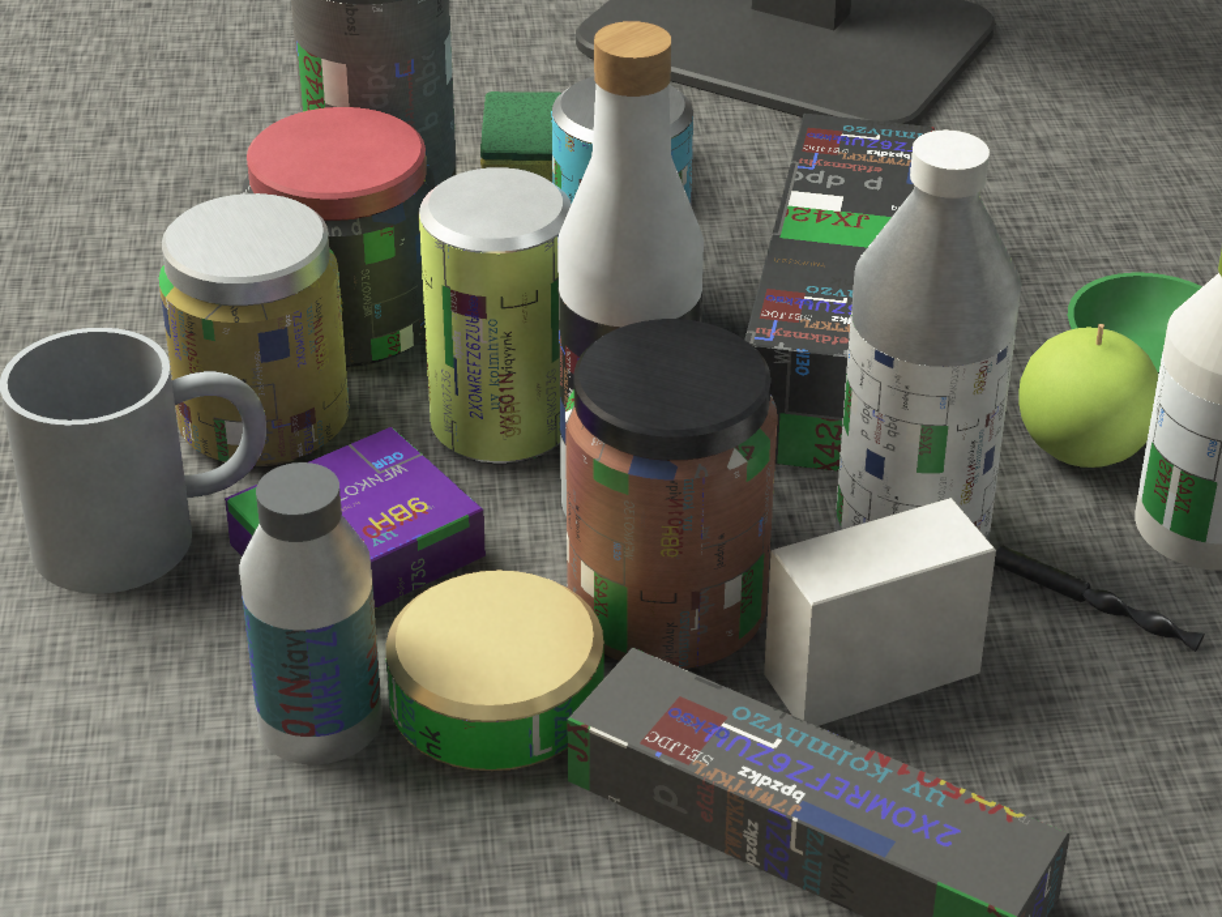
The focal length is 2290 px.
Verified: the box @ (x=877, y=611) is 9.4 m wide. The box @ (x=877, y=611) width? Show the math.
9.4 m can't be right, so I'll go by the picture.
Distance: about 91.2 cm
Edges: (766, 646), (991, 580)
Apparent span = sqrt((991 - 766)^2 + (646 - 580)^2) = 234 px
Actual span = distance * apparent span / focal length = 91.2 * 234 / 2290 = 9.3 cm
